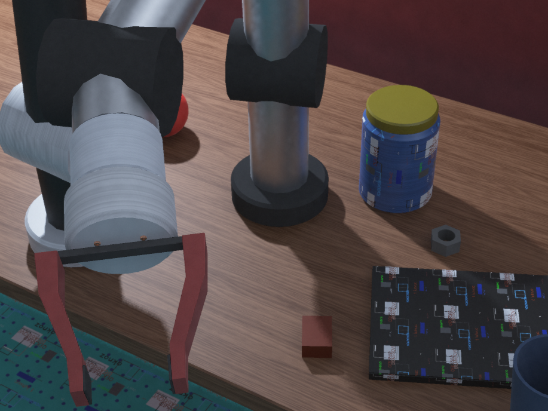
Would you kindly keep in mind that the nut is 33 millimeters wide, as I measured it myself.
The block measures 31 millimeters across.
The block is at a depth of 1012 millimeters.
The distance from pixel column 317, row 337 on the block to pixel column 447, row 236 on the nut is 226 millimeters.
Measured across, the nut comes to 33 millimeters.
